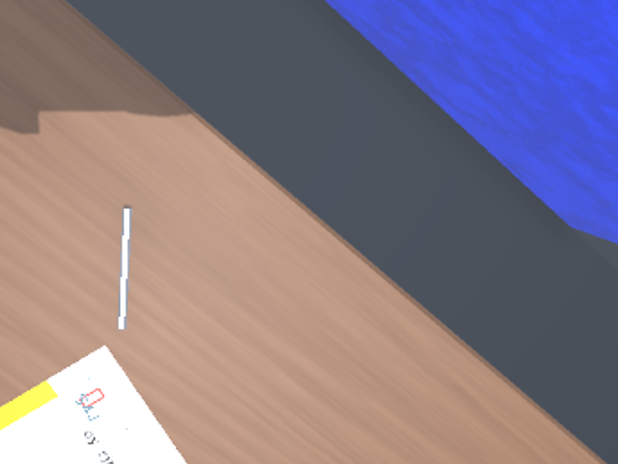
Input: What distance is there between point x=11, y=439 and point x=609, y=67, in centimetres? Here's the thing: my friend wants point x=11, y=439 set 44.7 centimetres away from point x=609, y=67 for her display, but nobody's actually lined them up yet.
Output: About 61 centimetres
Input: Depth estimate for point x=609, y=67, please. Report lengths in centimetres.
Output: About 71.9 centimetres
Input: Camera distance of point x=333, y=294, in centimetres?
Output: About 35.3 centimetres
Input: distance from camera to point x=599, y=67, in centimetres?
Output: About 73.5 centimetres
